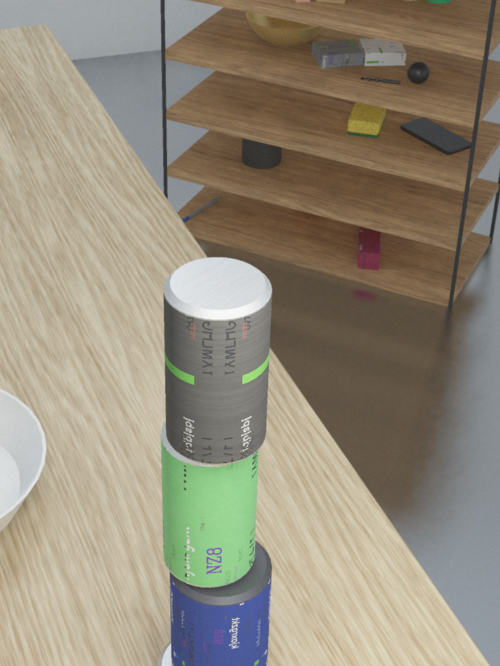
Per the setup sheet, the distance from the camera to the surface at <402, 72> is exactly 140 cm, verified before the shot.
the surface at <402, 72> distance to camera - 140 cm.
